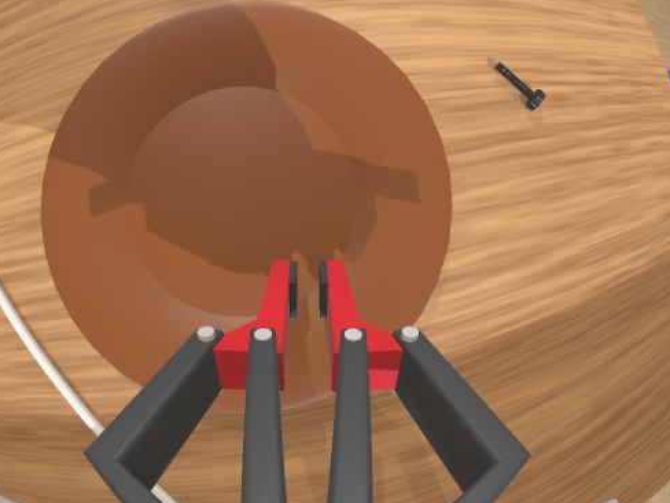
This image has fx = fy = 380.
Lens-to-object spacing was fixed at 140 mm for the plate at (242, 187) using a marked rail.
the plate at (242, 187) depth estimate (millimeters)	140
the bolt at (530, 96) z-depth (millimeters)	156
